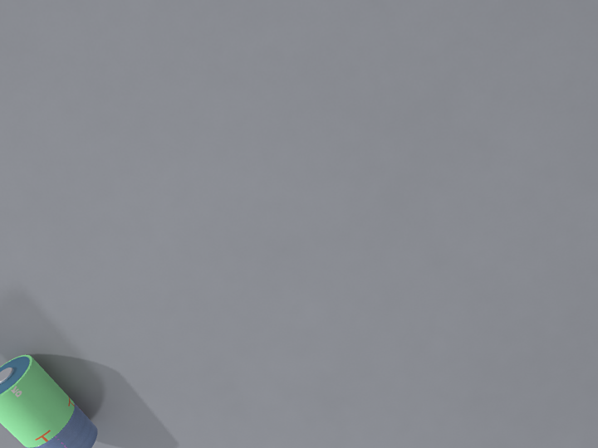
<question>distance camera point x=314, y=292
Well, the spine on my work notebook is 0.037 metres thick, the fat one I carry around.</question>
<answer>About 0.229 metres.</answer>
